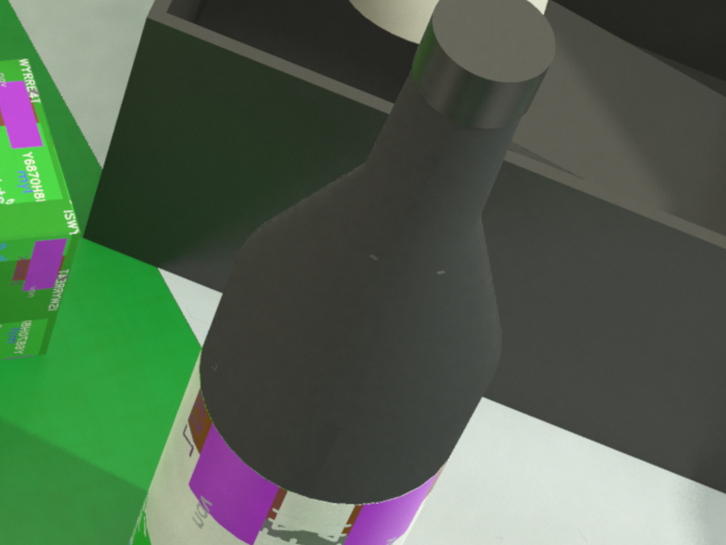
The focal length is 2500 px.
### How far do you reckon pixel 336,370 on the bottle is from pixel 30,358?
Around 24 centimeters, point to point.

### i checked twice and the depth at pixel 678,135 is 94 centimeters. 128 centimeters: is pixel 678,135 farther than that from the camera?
no

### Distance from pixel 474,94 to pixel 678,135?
Straight line: 38 centimeters.

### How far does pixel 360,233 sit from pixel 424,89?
5 centimeters

